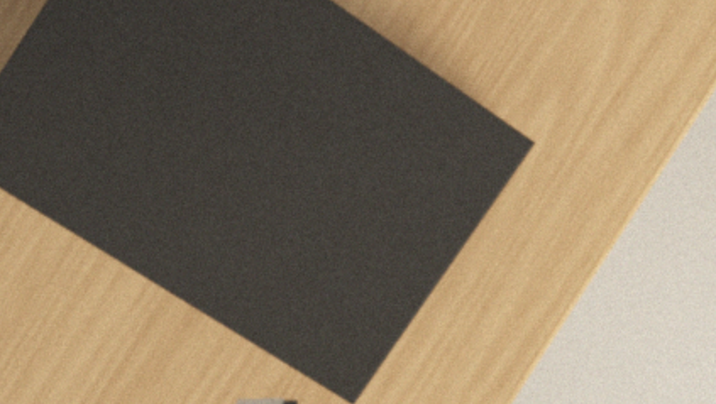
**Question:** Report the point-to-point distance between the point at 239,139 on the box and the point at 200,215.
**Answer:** Roughly 1.8 centimeters in a straight line.

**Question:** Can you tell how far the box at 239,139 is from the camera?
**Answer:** Close to 17.6 centimeters.

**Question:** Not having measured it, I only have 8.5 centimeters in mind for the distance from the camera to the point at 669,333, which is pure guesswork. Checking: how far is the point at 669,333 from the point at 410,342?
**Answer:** It's about 102.5 centimeters.

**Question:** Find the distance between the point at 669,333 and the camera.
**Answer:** It's 113.5 centimeters away.

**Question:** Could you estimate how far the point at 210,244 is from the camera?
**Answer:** I'd estimate 17.9 centimeters.

